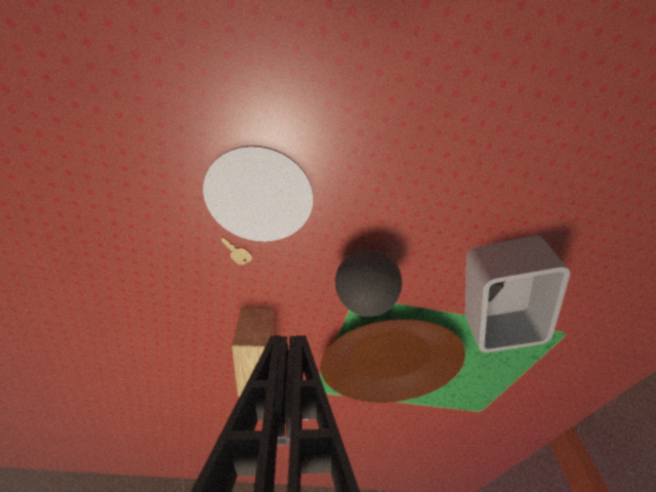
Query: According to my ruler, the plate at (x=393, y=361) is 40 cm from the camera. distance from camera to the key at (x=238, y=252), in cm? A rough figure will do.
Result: 29
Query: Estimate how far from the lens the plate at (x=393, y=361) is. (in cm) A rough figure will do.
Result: 40
